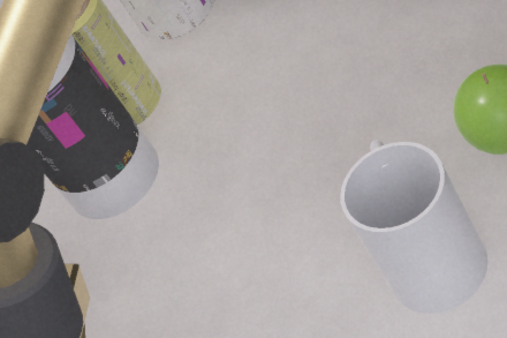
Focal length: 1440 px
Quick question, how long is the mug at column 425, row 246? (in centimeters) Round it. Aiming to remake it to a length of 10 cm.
13
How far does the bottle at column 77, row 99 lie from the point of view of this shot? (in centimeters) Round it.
115
